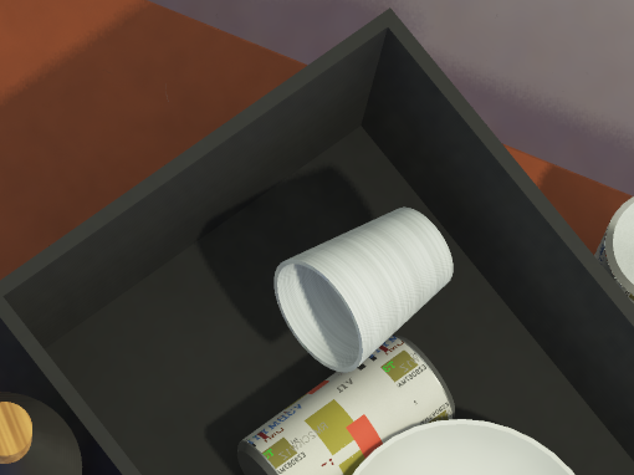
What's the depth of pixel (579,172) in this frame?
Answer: 10.9 feet
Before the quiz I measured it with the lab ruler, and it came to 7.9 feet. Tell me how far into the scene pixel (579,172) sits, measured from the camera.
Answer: 7.9 feet
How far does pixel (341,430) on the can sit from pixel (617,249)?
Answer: 0.5 feet
